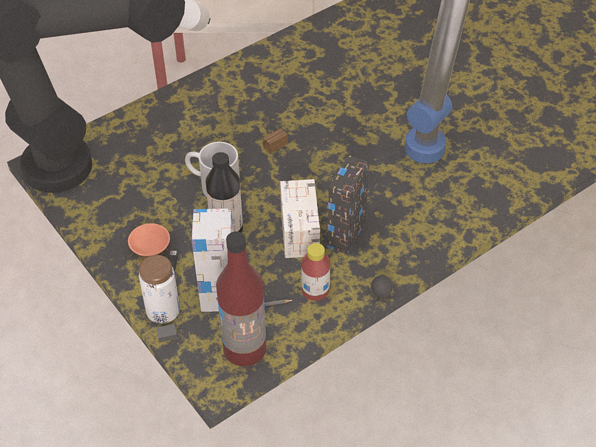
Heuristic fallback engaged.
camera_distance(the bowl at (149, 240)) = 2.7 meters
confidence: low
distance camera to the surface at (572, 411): 2.4 meters
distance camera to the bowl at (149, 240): 2 meters
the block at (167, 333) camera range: 1.8 meters
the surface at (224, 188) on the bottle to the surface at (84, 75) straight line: 1.5 meters
